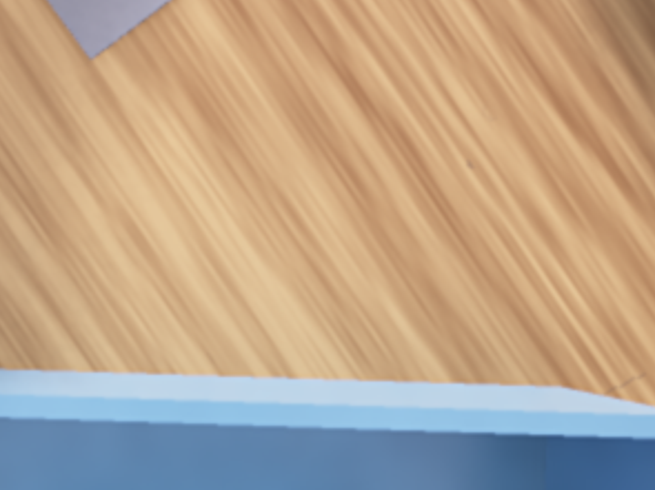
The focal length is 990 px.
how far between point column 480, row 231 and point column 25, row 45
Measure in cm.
Around 8.2 centimetres
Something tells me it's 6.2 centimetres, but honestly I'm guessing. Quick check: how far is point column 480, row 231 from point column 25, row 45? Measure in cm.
Around 8.2 centimetres
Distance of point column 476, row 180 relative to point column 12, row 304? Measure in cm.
Around 8 centimetres
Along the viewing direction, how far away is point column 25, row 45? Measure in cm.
Around 16.3 centimetres
